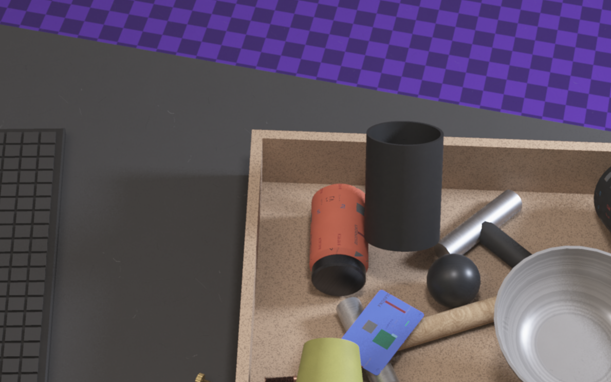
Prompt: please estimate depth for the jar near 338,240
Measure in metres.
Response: About 1.77 m.

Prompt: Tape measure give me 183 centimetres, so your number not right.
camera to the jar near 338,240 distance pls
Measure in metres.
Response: 1.83 m.

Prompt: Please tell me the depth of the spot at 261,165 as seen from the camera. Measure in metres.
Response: About 1.9 m.

